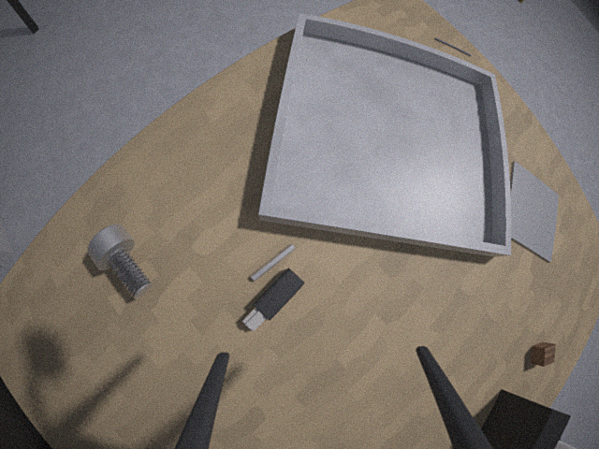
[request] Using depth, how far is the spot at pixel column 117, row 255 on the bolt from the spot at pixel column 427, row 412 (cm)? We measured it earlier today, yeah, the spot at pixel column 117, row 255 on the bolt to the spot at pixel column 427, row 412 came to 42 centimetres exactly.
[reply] The stated value is 42 centimetres.
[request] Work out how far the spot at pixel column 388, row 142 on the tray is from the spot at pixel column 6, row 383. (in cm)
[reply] I get 66 centimetres.
